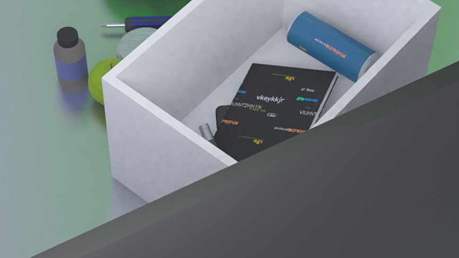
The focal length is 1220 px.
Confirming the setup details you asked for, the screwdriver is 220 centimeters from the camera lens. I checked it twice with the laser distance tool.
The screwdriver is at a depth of 220 centimeters.
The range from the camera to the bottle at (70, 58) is 208 centimeters.
